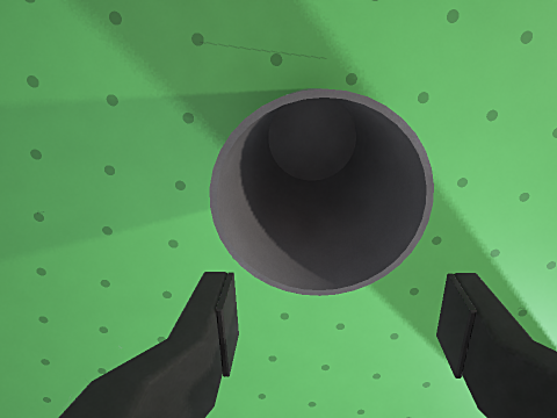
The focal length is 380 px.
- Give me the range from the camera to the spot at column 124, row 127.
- 0.258 m
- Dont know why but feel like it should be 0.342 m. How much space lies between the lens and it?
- 0.258 m
